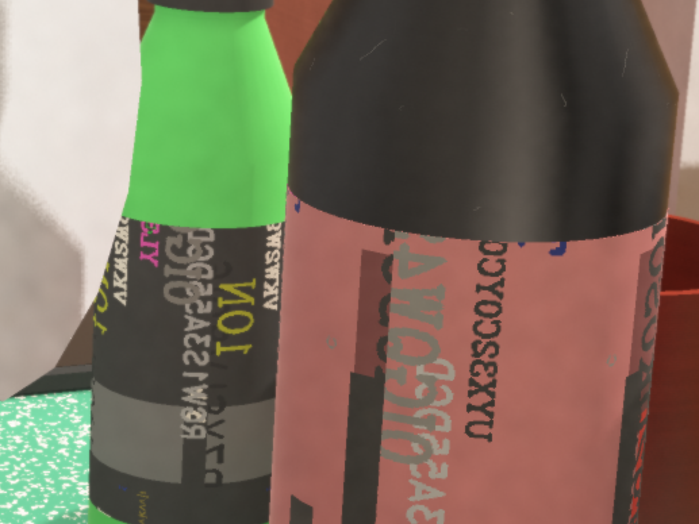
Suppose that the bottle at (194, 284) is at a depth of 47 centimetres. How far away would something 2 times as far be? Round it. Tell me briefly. Going by the figure you gave, it's 94 centimetres.
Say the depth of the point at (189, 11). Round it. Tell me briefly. Measured from the camera, the point at (189, 11) is 47 centimetres away.
